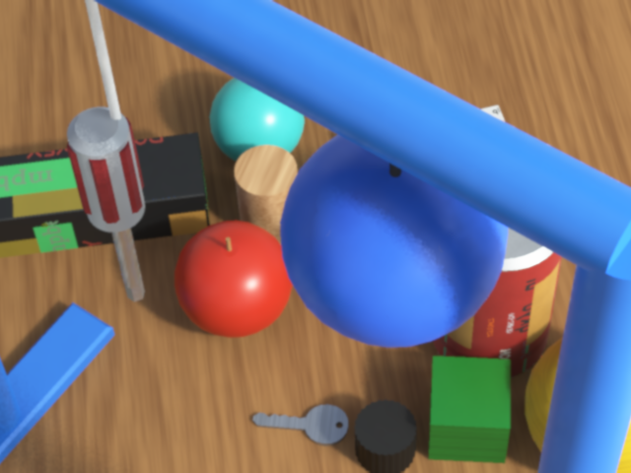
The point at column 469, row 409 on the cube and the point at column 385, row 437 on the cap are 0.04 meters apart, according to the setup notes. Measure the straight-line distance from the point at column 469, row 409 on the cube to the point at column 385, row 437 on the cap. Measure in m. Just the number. 0.04
